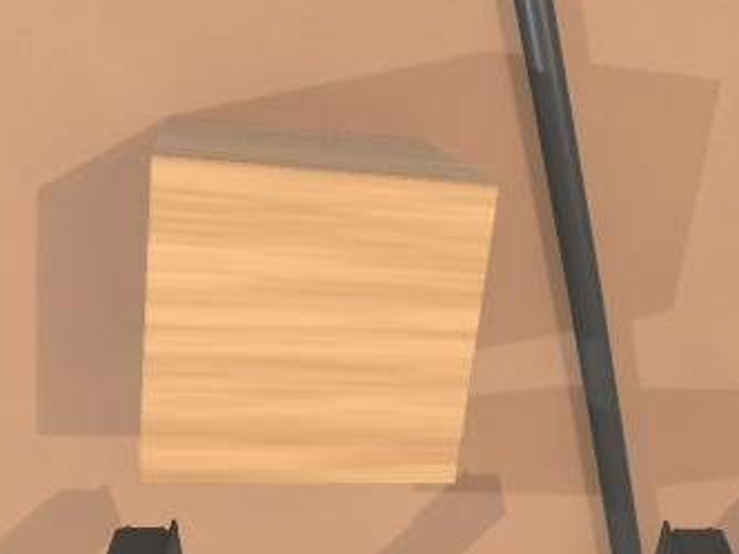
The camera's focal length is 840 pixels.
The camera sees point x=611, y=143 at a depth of 6.2 inches.
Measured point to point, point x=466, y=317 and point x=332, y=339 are 0.7 inches apart.
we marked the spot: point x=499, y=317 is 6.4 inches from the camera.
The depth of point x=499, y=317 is 6.4 inches.
